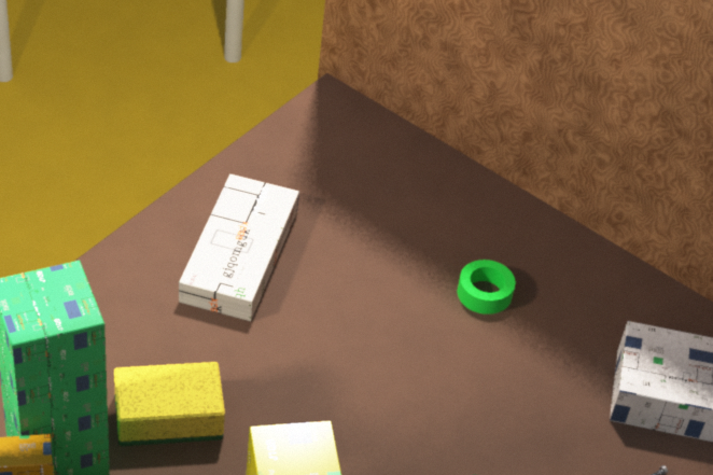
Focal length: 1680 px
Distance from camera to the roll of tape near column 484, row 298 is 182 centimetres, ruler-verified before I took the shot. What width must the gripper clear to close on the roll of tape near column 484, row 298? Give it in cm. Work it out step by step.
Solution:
Distance ≈ 182.0 cm, as given
Endpoints: (459, 281), (513, 292)
Size in the image = √((513 - 459)² + (292 - 281)²) = 55 px
True size = distance × size in the image / focal length = 182.0 × 55 / 1680 = 6.0 cm
